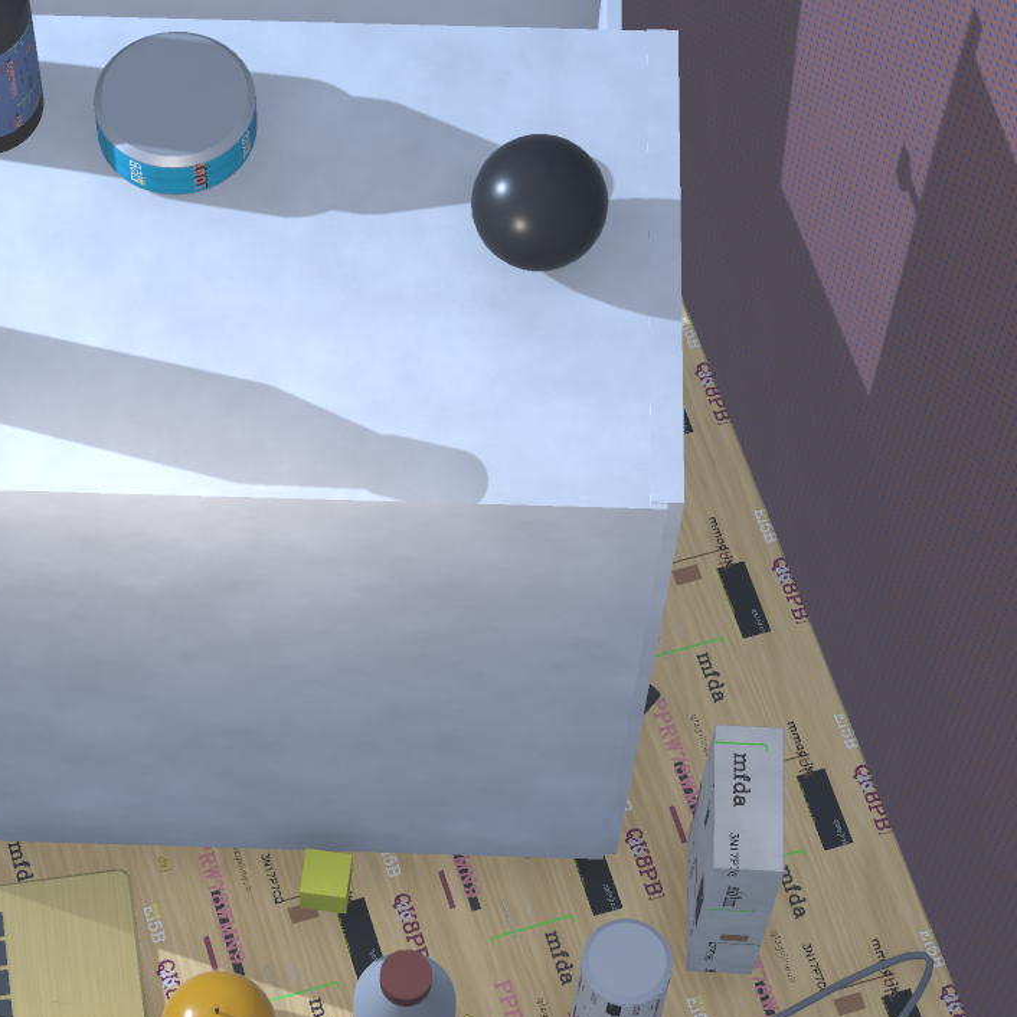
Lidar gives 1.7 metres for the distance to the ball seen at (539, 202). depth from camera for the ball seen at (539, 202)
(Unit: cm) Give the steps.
Depth = 170.0 cm (from the question)
So the depth is 170.0 cm.
